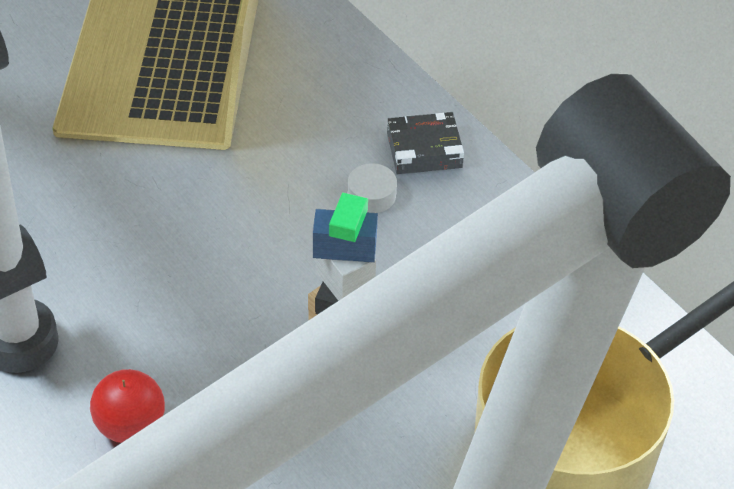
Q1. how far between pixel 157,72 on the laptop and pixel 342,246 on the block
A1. 504 mm

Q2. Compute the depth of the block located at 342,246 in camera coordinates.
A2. 1703 mm

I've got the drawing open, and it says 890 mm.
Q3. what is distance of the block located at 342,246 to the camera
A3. 890 mm

